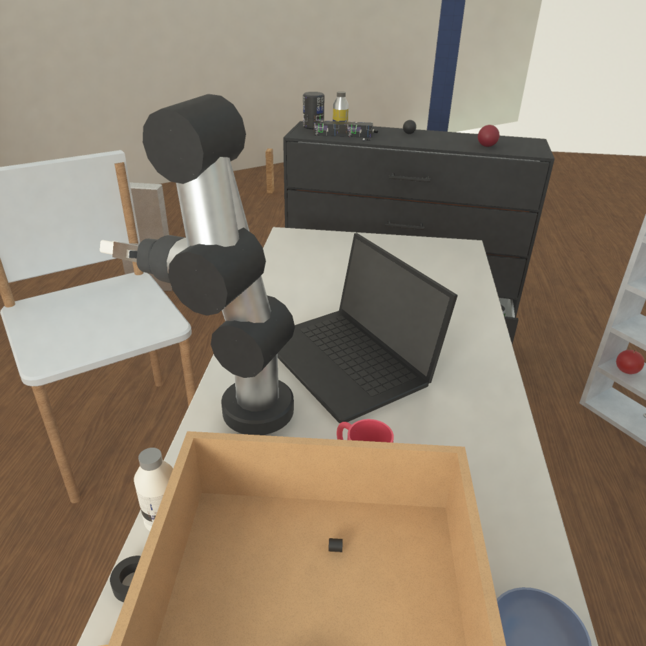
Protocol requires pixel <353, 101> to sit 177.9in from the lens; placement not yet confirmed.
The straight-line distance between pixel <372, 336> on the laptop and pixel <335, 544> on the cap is 20.7in.
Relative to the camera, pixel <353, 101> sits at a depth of 172.7in.
